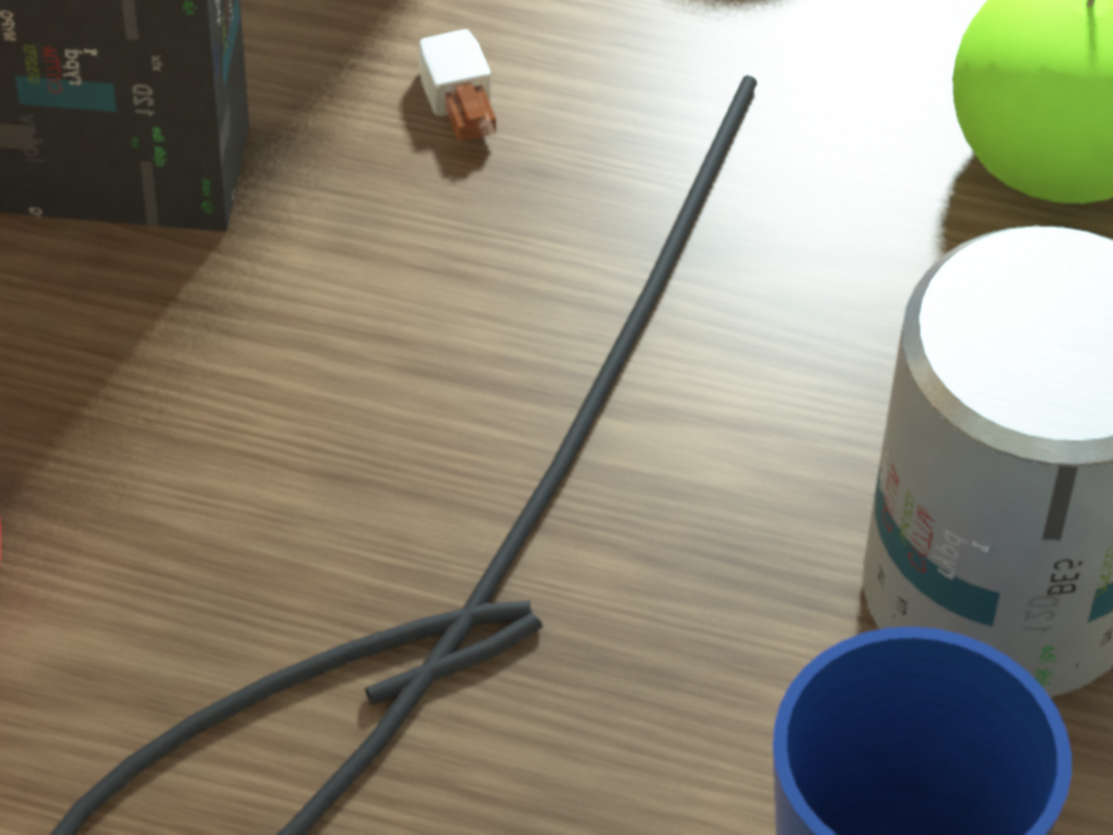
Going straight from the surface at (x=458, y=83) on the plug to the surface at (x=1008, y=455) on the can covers 26.3 centimetres.
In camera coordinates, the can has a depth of 78 centimetres.
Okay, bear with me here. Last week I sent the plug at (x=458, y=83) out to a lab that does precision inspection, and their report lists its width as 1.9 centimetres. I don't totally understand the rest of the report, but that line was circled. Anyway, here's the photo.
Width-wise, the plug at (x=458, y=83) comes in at 1.9 centimetres.
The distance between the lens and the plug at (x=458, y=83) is 97.5 centimetres.
